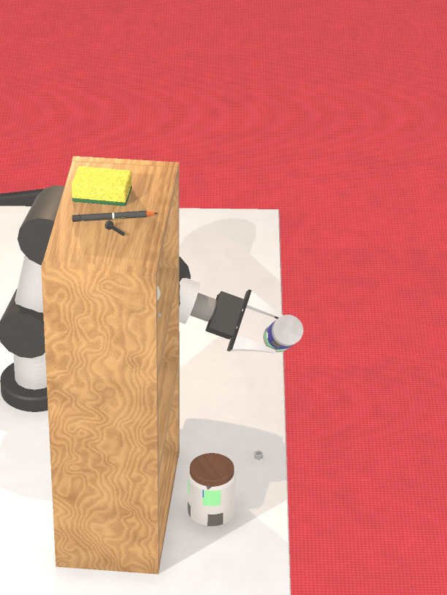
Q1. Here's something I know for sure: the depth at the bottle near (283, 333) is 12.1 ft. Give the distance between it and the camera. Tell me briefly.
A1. 12.1 ft from the camera.

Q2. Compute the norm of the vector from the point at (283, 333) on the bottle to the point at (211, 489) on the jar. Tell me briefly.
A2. Straight line: 1 ft.

